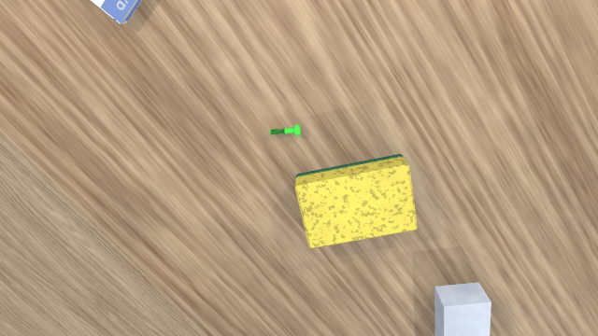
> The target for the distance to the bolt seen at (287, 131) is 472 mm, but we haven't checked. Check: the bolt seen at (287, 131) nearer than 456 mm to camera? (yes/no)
yes
